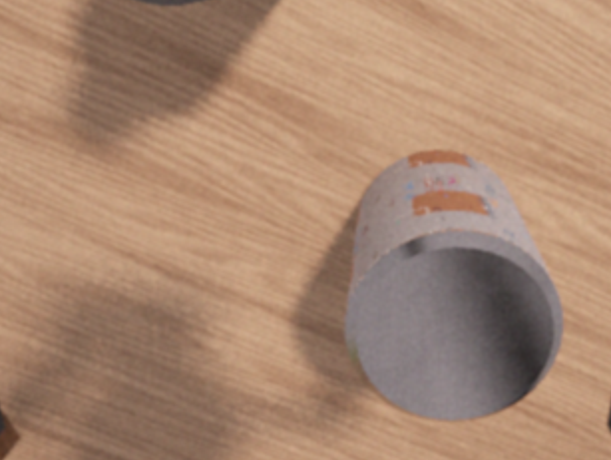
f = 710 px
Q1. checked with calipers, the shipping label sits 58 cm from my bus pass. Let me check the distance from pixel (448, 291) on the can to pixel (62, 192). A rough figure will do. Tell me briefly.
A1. Close to 21 cm.

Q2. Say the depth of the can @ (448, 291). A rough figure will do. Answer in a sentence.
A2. I'd say 23 cm.

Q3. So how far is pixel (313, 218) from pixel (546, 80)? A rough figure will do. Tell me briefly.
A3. Close to 12 cm.

